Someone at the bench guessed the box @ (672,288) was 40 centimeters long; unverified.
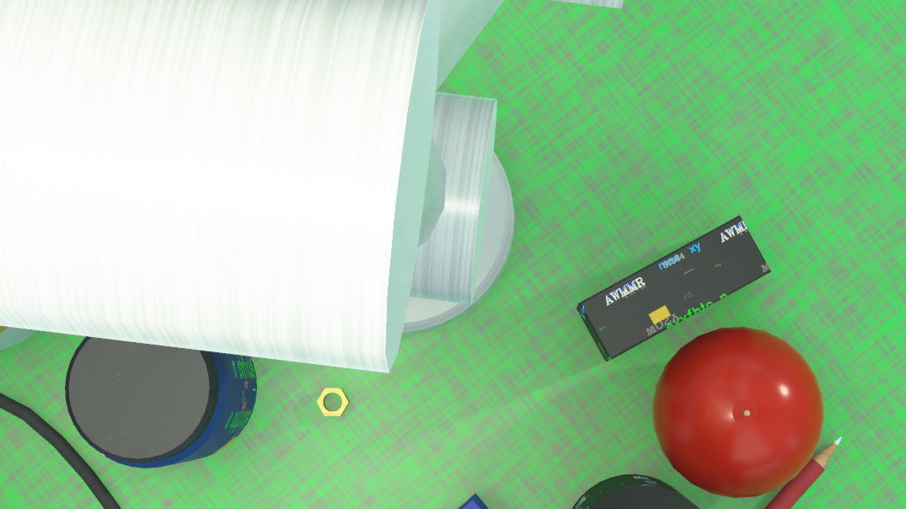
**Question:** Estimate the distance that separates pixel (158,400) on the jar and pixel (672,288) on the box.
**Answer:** About 22.7 centimeters

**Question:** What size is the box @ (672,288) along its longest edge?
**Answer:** About 8.2 centimeters

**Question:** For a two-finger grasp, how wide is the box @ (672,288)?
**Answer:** About 2.8 centimeters

